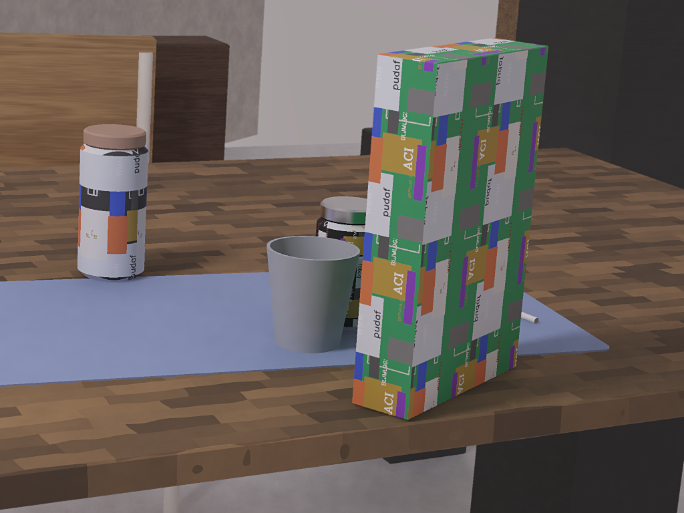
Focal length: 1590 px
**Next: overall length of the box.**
0.3 meters.

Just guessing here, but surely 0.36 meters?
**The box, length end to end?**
0.3 meters.

